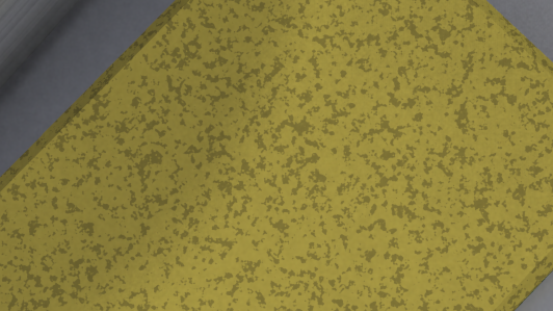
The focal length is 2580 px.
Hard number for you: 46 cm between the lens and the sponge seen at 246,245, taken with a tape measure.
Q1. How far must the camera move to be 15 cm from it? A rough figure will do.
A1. 31 cm.

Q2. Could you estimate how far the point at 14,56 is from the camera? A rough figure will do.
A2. 49 cm.

